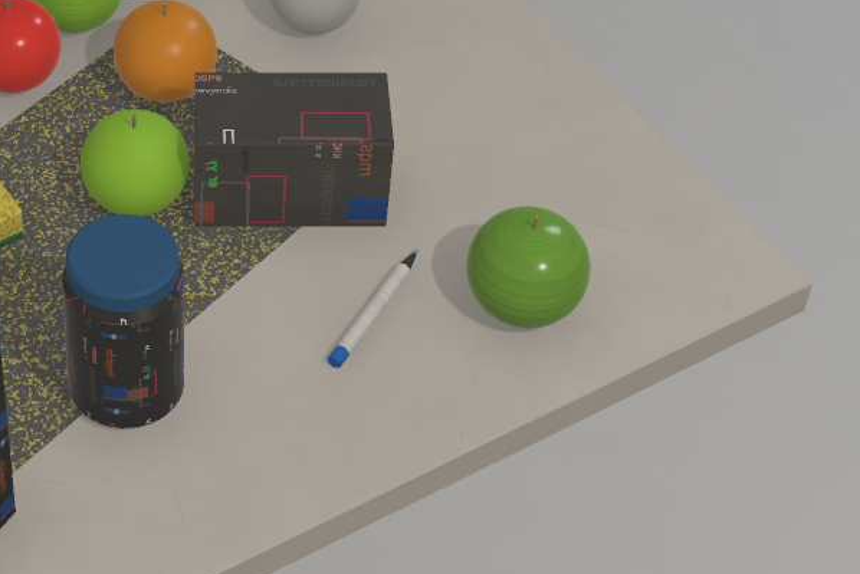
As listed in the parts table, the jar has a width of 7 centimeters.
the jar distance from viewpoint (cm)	123
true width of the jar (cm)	7
